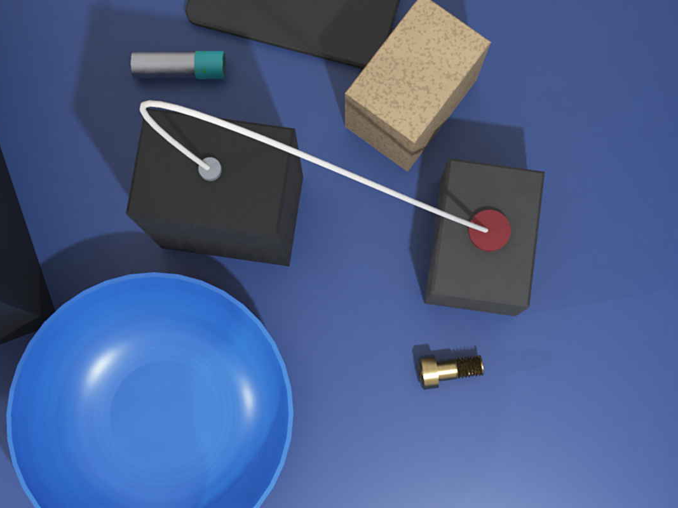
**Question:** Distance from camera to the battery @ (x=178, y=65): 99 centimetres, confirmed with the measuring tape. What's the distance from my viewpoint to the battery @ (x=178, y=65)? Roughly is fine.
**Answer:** 99 centimetres.

